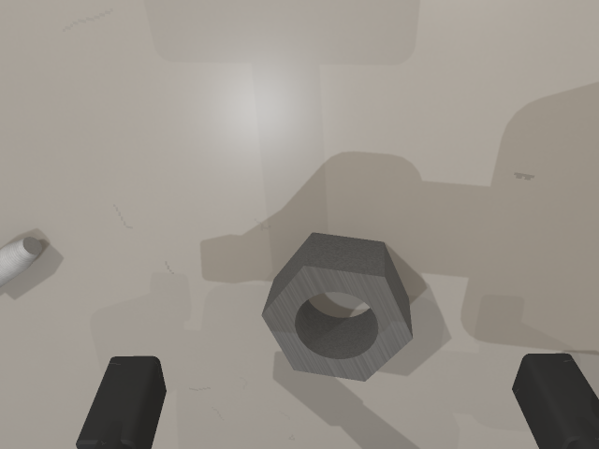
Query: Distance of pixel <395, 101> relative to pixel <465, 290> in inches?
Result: 2 inches
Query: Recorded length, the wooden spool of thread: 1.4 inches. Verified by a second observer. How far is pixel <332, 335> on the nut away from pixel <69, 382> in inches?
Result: 4 inches
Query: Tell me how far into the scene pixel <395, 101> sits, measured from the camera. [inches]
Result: 4 inches
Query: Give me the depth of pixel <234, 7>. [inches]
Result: 4 inches
